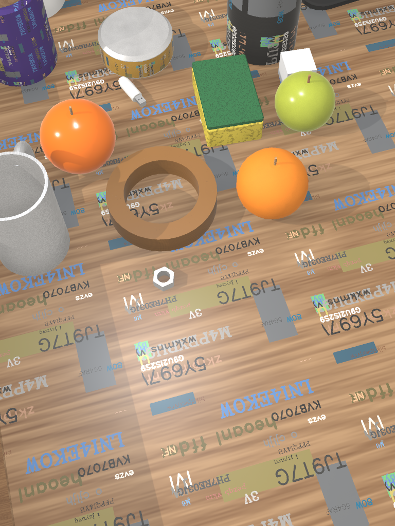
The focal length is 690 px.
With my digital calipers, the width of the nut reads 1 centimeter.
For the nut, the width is 1 centimeter.
